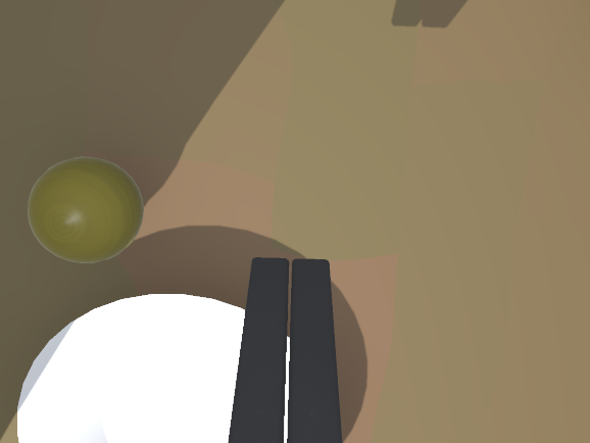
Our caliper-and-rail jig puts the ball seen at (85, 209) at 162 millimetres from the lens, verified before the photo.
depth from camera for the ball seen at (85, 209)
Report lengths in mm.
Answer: 162
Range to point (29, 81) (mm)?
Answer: 188
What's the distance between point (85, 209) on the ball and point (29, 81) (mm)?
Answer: 66
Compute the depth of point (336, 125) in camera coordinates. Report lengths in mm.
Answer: 191
